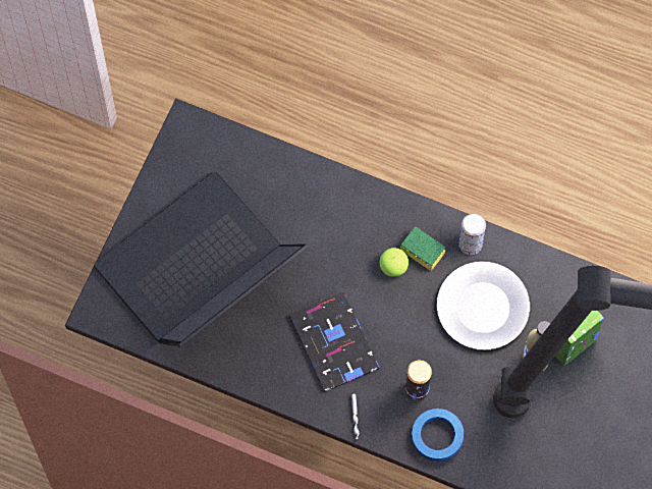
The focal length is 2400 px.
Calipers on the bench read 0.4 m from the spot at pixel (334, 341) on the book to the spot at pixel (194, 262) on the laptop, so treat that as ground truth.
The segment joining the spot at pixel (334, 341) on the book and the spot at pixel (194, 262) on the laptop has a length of 0.4 m.
